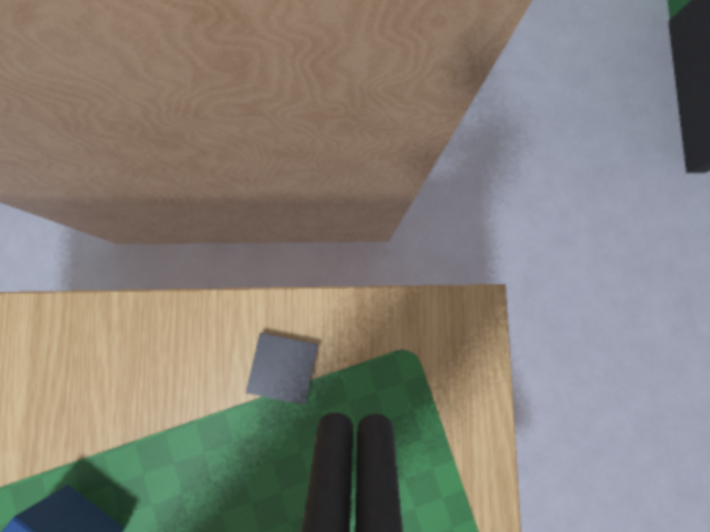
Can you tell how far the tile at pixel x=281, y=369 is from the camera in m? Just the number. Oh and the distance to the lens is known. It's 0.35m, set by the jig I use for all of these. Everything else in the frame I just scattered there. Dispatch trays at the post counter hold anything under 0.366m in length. 0.35
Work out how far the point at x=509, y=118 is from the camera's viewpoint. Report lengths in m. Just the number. 1.43
